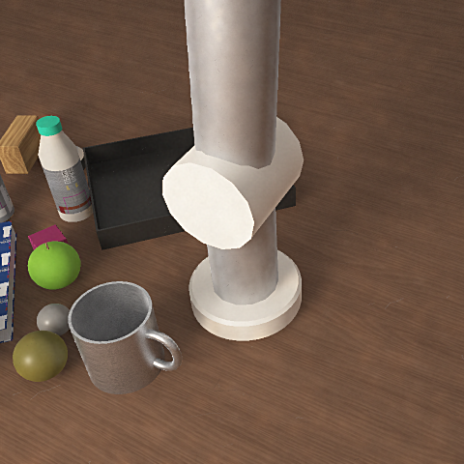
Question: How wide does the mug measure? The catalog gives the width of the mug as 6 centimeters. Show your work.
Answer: True size ≈ 6.0 cm (from the question)
Answer: 6.0 cm
